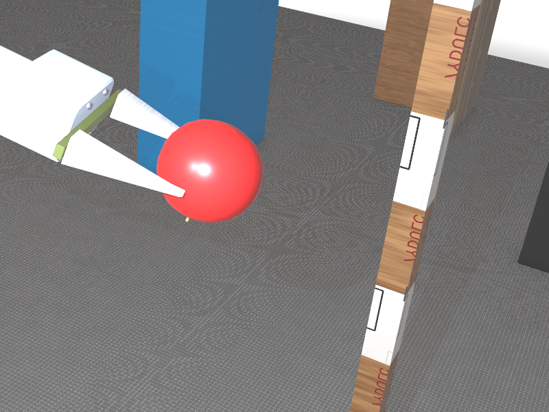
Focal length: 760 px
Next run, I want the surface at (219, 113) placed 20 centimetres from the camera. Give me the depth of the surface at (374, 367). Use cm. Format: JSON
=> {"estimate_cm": 119.4}
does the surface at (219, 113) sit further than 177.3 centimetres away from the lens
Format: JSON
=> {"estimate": true}
